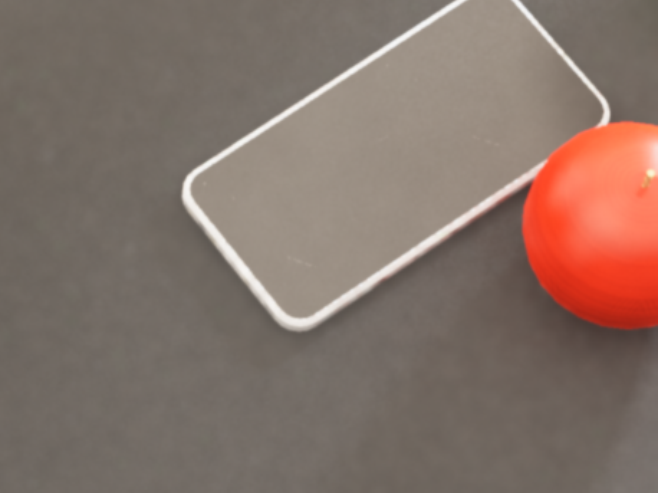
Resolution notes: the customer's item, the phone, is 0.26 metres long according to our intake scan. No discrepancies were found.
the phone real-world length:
0.26 metres
